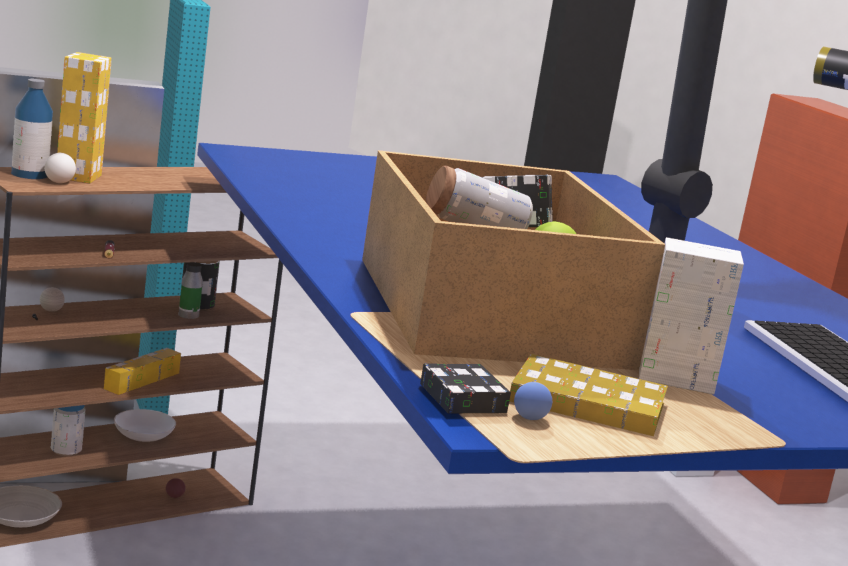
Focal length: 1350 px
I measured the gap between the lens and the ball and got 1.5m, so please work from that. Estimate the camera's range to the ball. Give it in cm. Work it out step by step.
Distance ≈ 150.0 cm, as given
So the depth is 150.0 cm.
